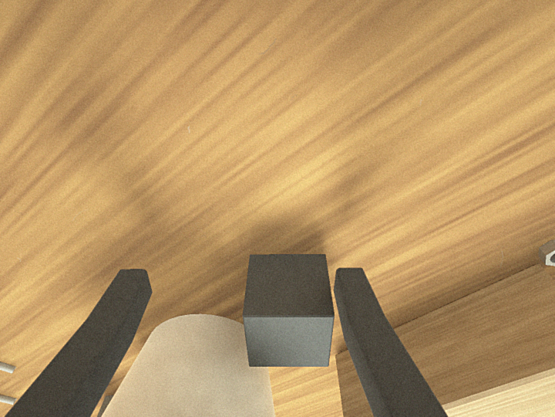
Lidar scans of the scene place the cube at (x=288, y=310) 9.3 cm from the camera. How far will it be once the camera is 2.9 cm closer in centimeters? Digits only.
6.4

